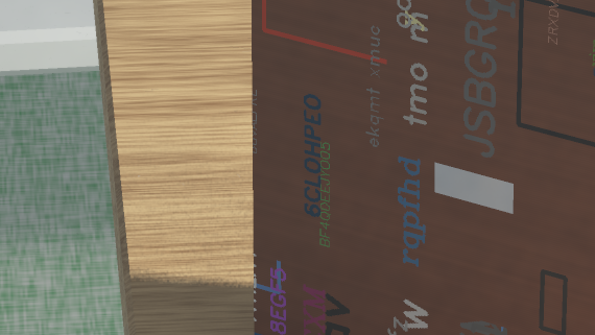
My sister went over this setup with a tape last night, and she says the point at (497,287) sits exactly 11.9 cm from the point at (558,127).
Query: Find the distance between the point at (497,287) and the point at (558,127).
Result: 11.9 cm
